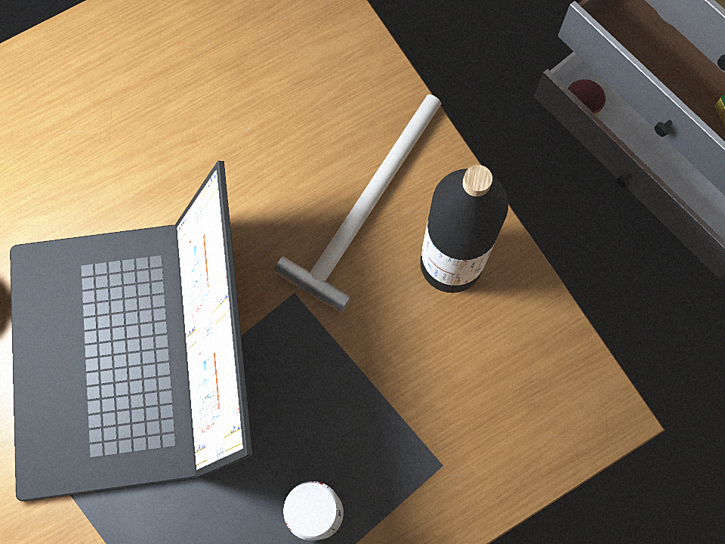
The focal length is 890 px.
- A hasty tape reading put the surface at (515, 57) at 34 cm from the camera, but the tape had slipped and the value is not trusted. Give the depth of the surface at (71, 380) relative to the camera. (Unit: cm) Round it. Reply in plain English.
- The camera sees the surface at (71, 380) at a depth of 119 cm.
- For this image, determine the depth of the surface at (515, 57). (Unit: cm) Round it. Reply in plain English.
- The depth of the surface at (515, 57) is 211 cm.
